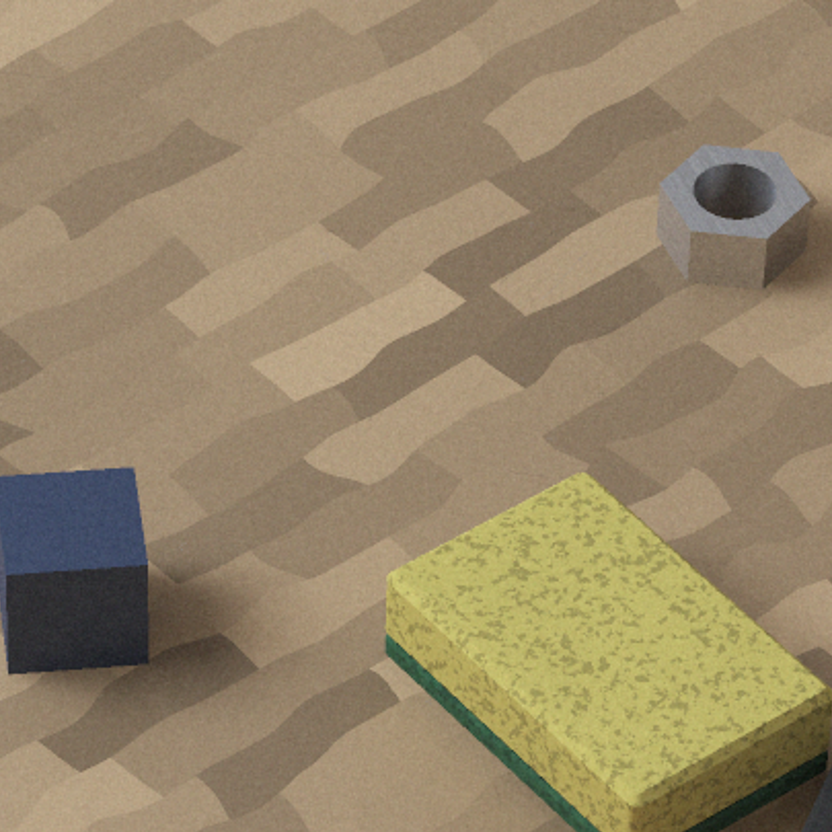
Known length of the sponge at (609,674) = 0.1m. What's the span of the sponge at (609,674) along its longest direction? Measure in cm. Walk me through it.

Actual span ≈ 10.0 cm, as given
There's nothing to calculate: the length is 10.0 cm.
